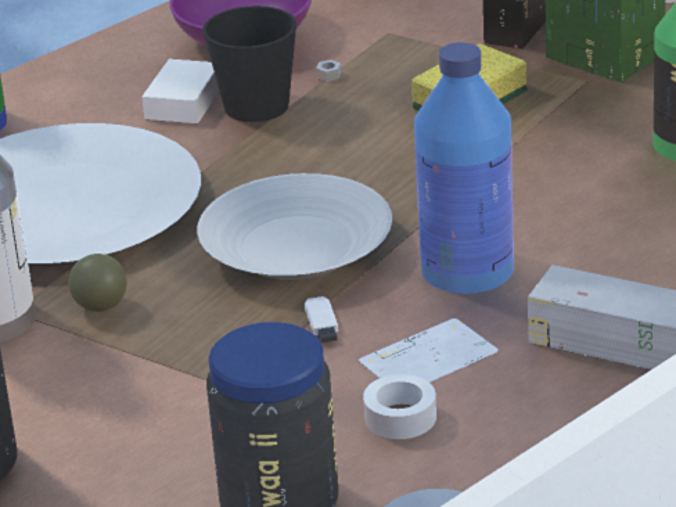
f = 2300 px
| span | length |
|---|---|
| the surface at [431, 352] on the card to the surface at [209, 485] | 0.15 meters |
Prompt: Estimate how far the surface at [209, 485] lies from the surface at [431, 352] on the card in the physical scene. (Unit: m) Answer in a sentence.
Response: You said it's 0.15 meters.

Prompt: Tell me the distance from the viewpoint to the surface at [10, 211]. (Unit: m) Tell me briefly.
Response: 1.19 meters from the camera.

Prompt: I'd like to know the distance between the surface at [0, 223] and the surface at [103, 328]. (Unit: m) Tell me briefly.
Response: 0.08 meters

